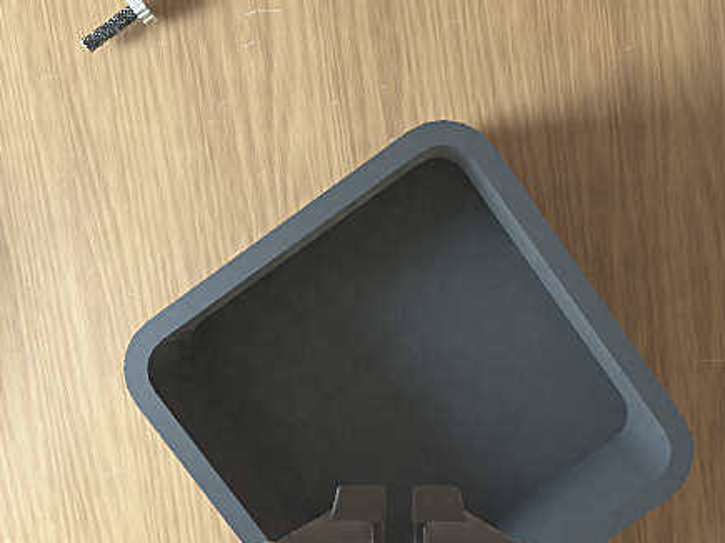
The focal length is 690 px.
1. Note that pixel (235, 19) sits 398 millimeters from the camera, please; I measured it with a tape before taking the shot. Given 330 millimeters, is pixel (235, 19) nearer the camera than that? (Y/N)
N
